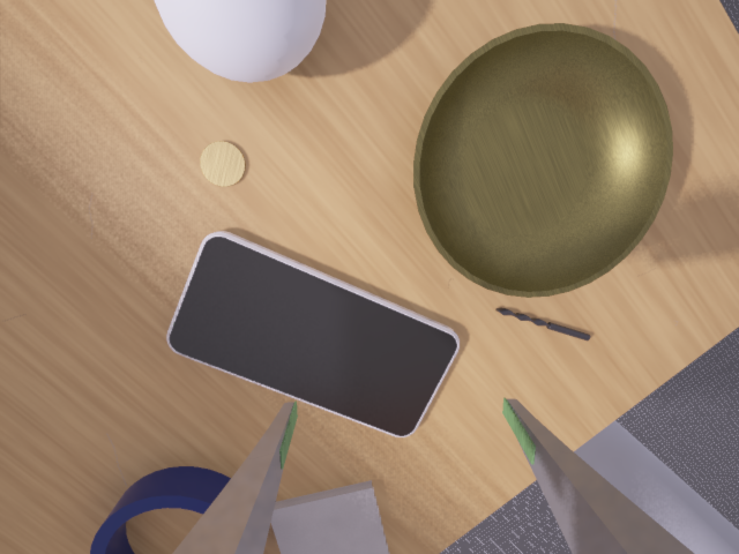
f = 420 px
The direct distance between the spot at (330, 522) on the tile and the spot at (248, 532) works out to 20.3 cm.
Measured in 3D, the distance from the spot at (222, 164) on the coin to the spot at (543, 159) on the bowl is 16.5 cm.
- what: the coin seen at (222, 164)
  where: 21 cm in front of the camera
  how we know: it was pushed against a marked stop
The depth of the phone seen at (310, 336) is 22.7 cm.
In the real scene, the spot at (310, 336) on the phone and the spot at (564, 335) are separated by 14.5 cm, point to point.
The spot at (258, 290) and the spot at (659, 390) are 148.8 cm apart.
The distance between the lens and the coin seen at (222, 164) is 21 cm.
